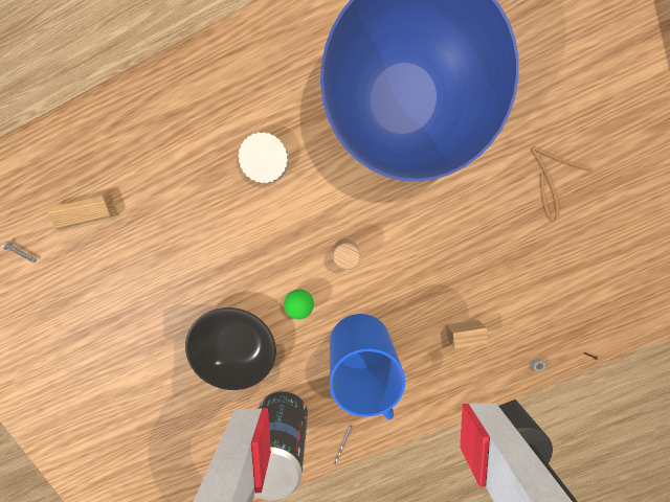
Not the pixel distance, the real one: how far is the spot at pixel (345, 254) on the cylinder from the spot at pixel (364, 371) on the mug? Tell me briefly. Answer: I get 18 cm.
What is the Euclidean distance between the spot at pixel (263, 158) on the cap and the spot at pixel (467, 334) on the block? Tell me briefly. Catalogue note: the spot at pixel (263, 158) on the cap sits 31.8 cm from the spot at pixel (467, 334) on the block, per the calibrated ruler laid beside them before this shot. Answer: The stated value is 31.8 cm.
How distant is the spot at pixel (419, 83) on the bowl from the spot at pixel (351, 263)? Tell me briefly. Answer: I get 21.2 cm.
